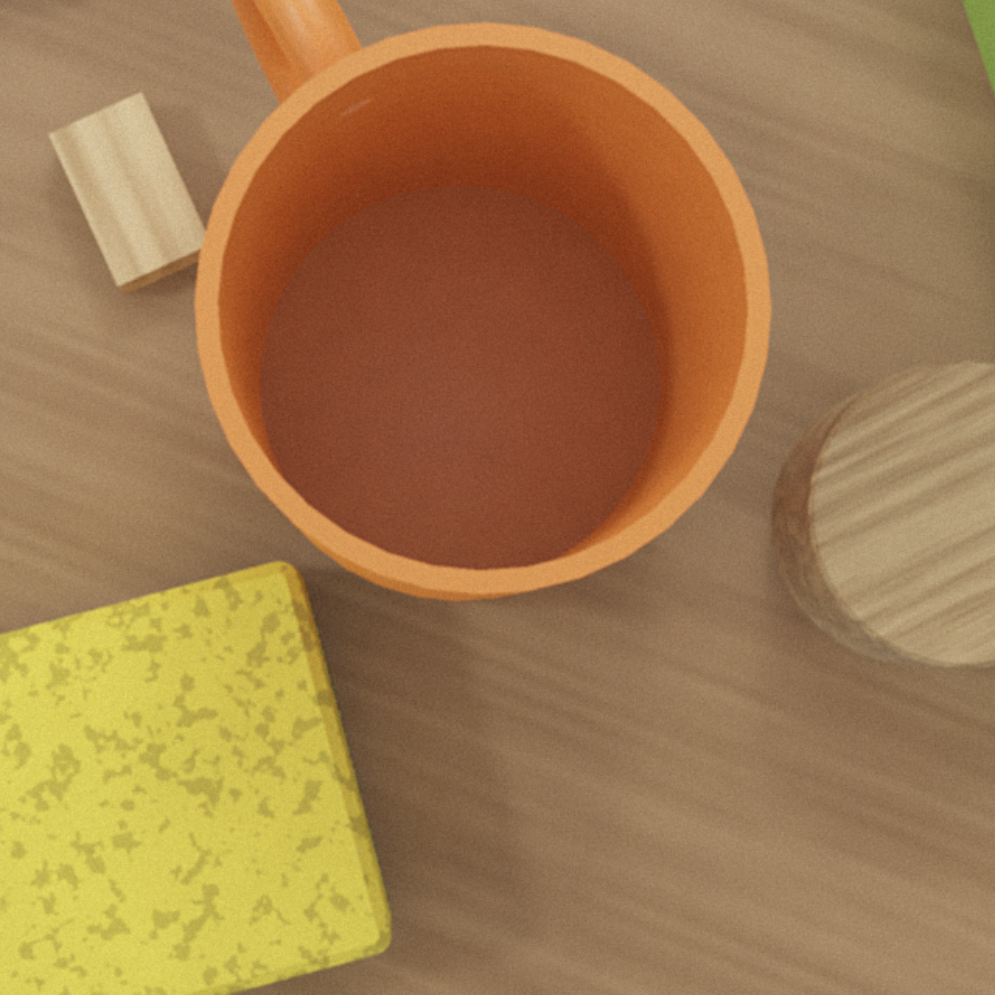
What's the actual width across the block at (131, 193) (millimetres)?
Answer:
17 millimeters
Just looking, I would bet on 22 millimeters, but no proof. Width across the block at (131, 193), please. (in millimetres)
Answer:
17 millimeters
